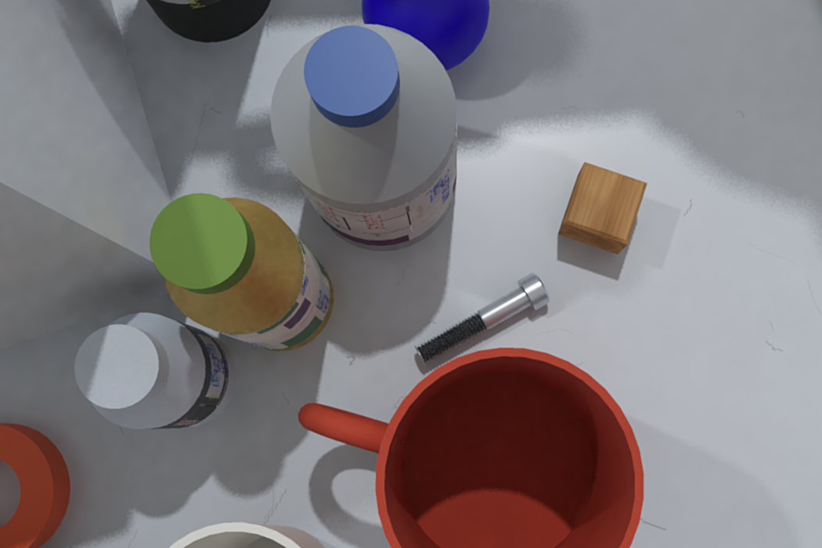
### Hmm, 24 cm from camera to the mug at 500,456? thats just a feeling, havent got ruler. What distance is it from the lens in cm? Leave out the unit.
44

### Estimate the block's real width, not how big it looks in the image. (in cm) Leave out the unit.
3

